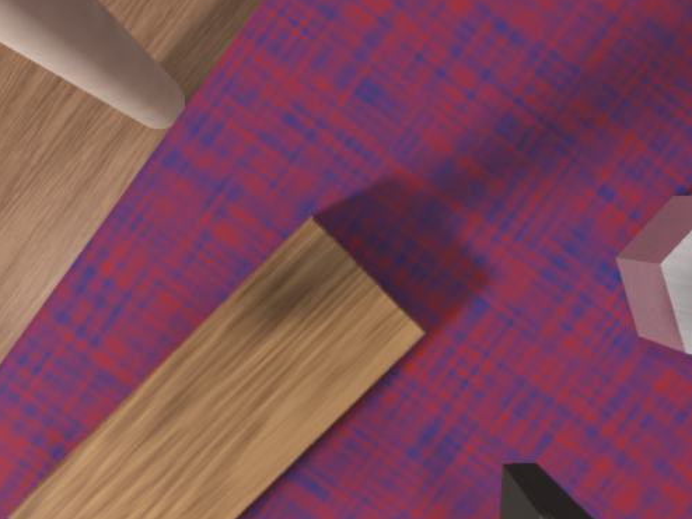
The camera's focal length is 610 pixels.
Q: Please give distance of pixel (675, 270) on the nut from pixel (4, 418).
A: 17.2 centimetres
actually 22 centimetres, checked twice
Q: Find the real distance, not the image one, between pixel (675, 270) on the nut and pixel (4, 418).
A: 22 centimetres
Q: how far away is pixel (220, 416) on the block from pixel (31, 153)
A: 131 centimetres
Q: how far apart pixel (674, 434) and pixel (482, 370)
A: 7.1 centimetres
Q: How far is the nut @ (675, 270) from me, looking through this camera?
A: 19 centimetres
